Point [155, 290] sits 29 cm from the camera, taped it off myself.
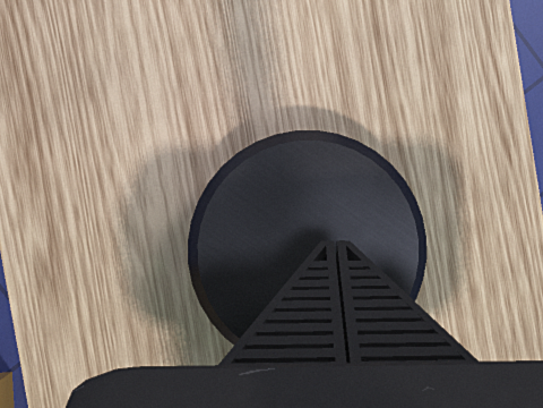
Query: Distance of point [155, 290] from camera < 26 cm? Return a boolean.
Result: false
